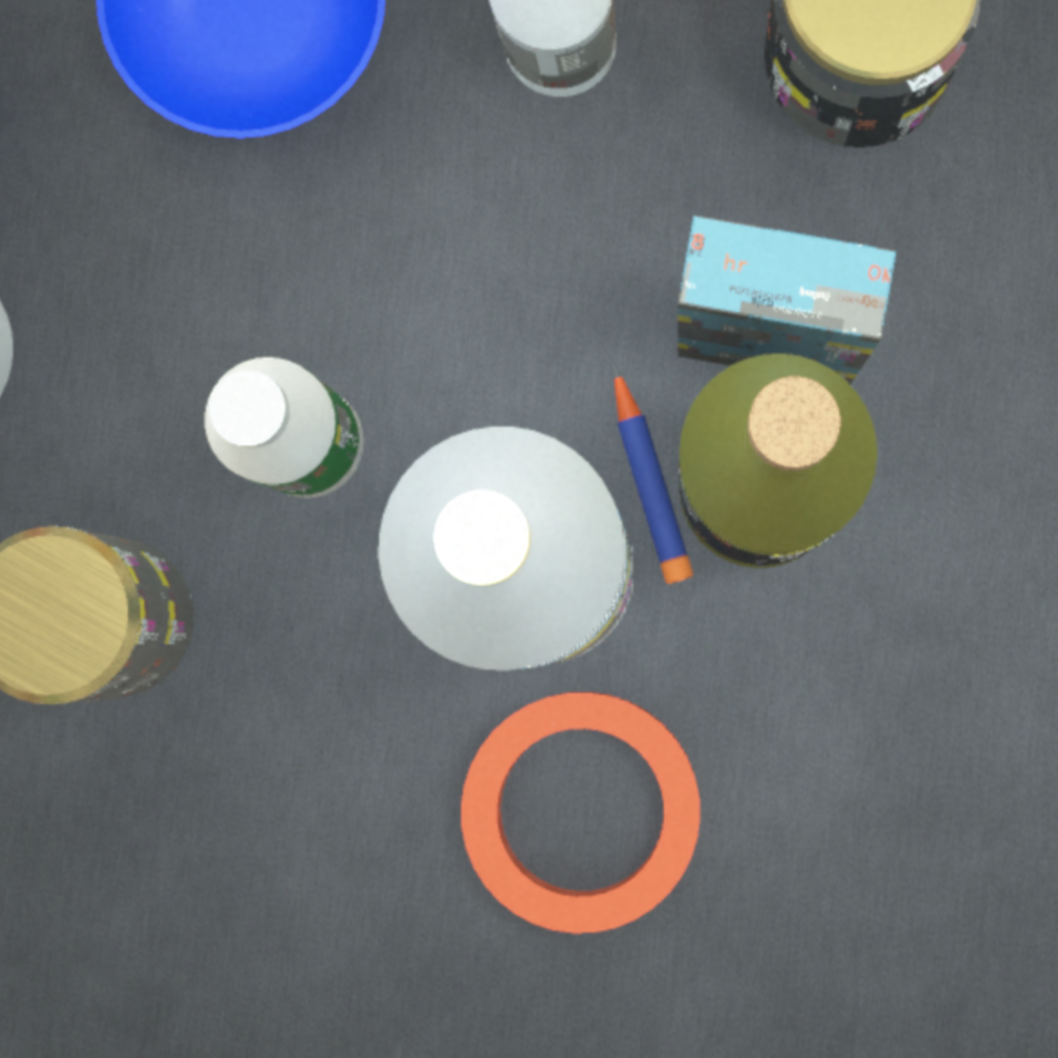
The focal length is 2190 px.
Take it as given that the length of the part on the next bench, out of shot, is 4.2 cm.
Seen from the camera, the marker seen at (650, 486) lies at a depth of 101.3 cm.
